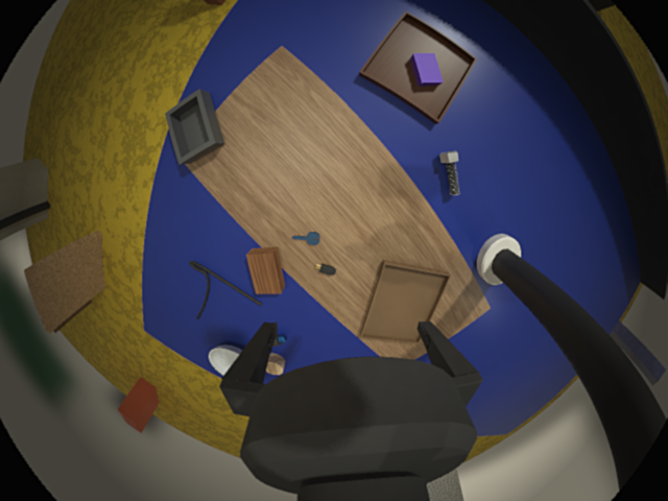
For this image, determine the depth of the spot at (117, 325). 155.1 centimeters
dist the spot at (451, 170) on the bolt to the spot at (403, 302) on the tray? 22.5 centimeters
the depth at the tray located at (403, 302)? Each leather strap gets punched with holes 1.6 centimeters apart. 37.6 centimeters
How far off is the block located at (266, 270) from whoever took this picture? 33.8 centimeters
